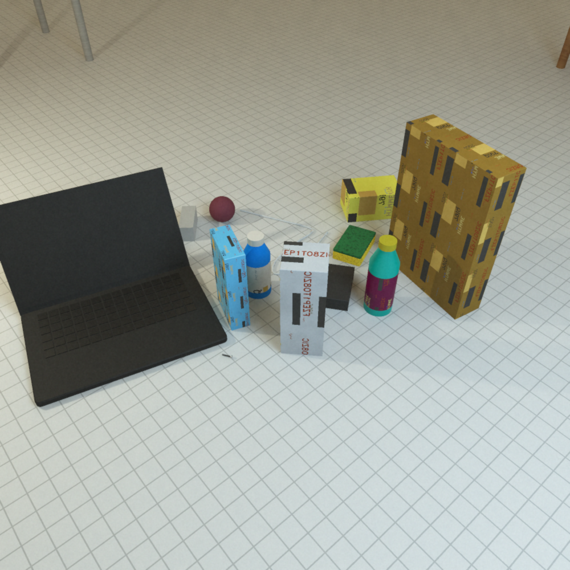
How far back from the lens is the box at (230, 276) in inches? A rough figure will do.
34 inches

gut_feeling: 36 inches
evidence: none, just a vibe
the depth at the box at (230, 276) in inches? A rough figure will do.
34 inches

